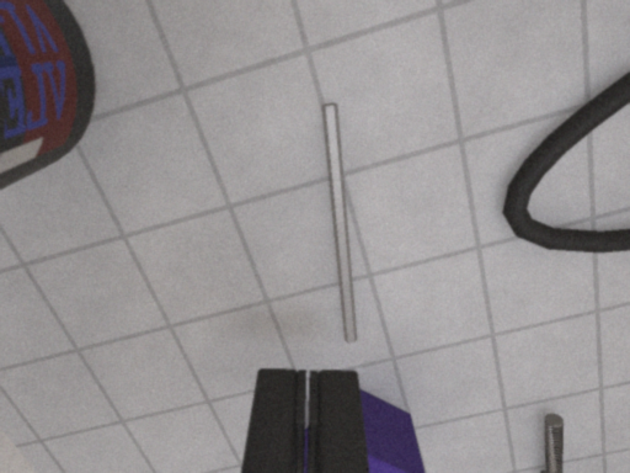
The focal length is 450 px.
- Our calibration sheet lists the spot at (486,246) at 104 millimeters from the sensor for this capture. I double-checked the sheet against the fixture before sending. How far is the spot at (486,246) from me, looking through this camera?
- 104 millimeters
